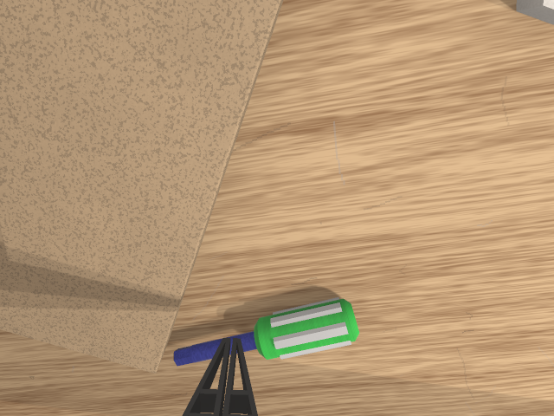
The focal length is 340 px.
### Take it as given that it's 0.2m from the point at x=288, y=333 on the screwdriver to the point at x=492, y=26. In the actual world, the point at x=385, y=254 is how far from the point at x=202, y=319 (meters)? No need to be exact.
0.14

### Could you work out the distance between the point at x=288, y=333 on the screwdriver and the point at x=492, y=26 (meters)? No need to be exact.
0.2

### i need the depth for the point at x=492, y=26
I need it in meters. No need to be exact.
0.17

